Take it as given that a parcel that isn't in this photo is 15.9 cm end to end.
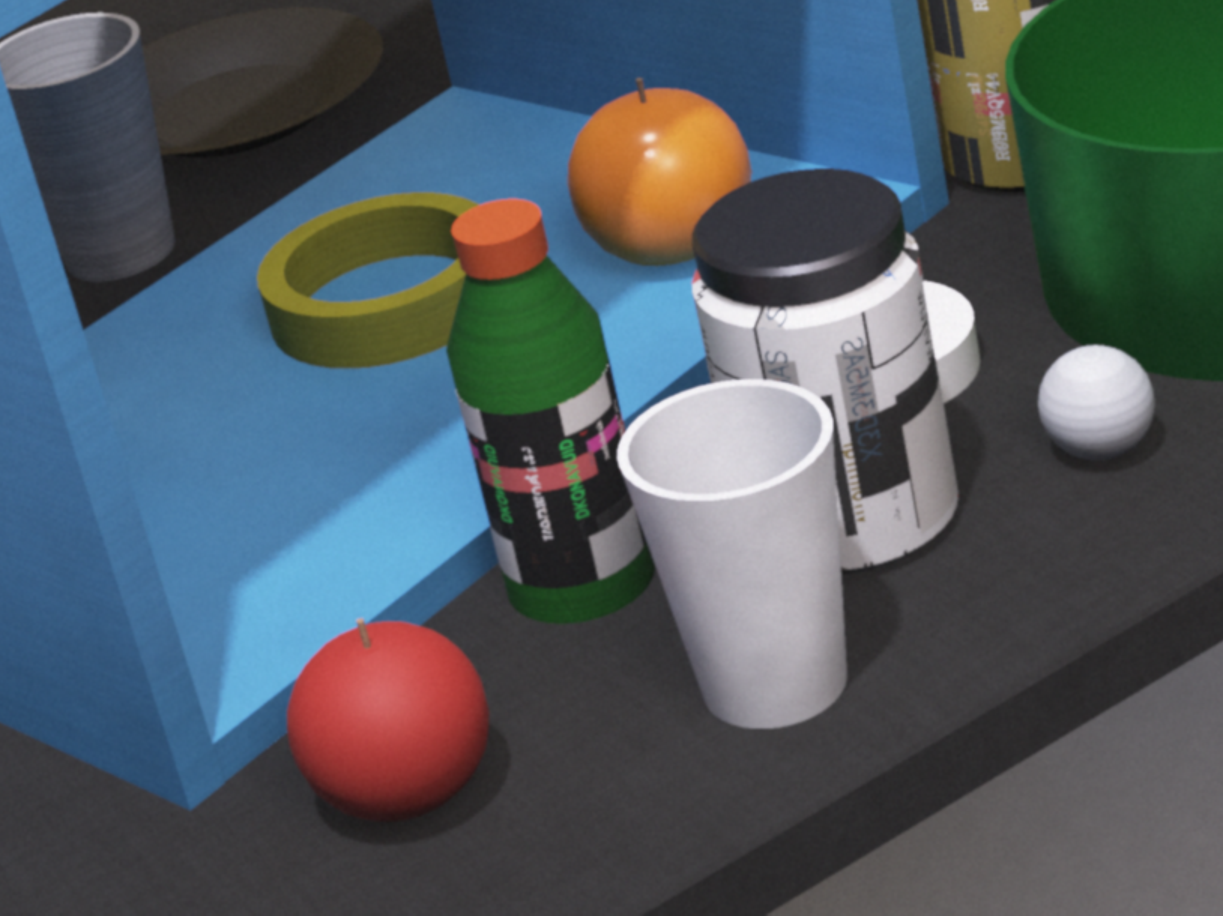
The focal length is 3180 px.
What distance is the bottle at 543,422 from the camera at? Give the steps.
Physical span ≈ 15.1 cm
Opposite edges: (491, 203), (591, 619)
Apparent span = √((591 - 491)² + (619 - 203)²) = 428 px
Distance from the camera = focal length × physical span / apparent span = 3180 × 15.1 / 428 = 112.2 cm
